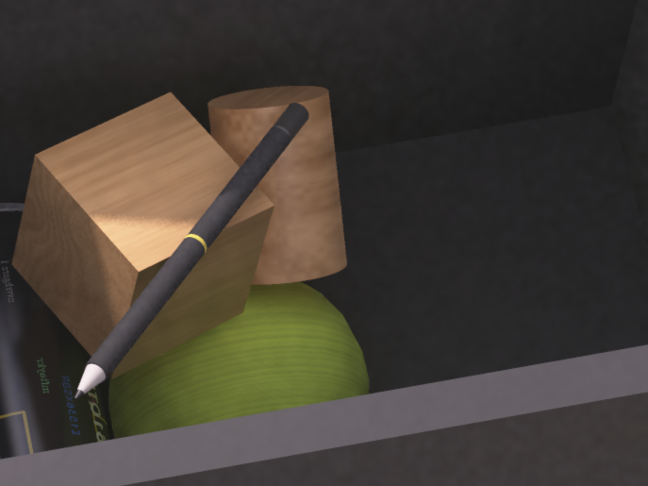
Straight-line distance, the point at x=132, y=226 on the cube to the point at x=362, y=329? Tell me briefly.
16.2cm
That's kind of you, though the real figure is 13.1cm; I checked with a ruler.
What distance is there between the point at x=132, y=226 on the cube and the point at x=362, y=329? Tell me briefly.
Straight line: 13.1cm.
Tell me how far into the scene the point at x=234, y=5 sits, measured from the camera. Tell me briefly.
95.8cm.
